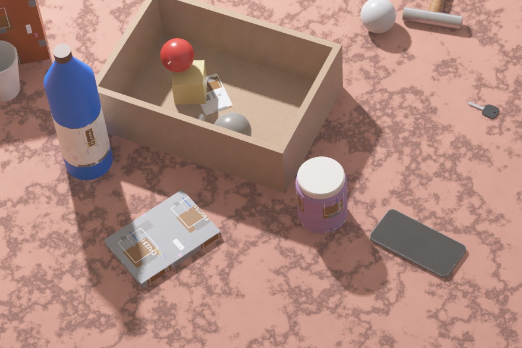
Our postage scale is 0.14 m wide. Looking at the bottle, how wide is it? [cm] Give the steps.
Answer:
Depth: about 279.0 cm
Edge pixels: (52, 117), (101, 105)
Size in pixels = sqrt((101 - 52)^2 + (117 - 105)^2) = 50 px
Focal length: about 1620 px
Actual size = depth * size in pixels / focal length = 279.0 * 50 / 1620 = 8.6 cm
